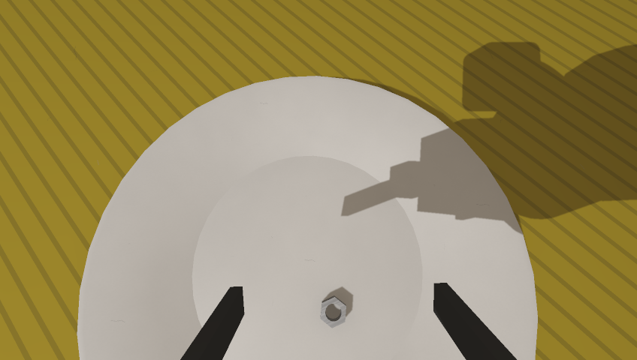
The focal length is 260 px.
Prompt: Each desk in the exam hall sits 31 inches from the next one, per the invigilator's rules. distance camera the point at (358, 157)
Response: 6.5 inches

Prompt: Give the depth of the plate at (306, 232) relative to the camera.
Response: 6.1 inches

